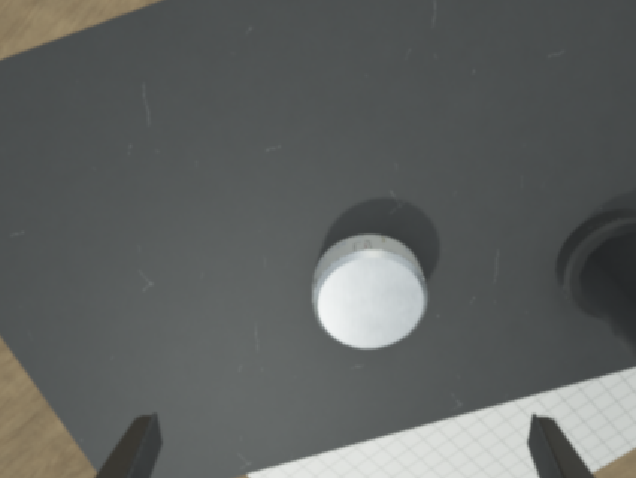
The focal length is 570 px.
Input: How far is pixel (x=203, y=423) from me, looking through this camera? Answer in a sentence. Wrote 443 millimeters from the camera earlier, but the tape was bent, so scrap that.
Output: The scene depth at pixel (x=203, y=423) is 511 millimeters.
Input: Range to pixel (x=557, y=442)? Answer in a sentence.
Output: Measured from the camera, pixel (x=557, y=442) is 97 millimeters away.
